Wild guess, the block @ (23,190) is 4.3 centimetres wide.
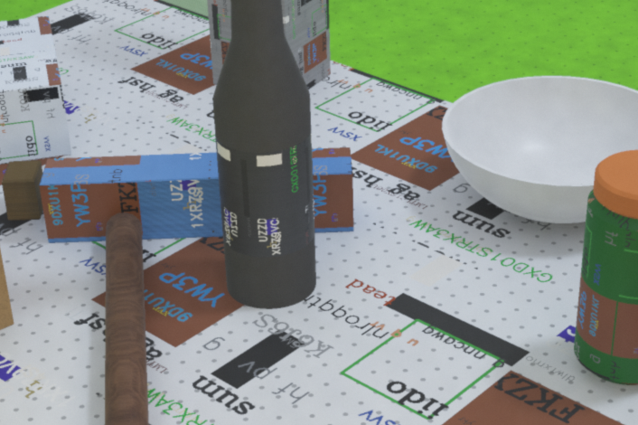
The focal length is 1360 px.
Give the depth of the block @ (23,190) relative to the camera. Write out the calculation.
Actual span ≈ 2.6 cm
Edge pixels: (3, 190), (39, 190)
Span in the image = 39 - 3 = 36 px
Distance = focal length · actual span / span in the image = 1360 · 2.6 / 36 = 98.2 cm
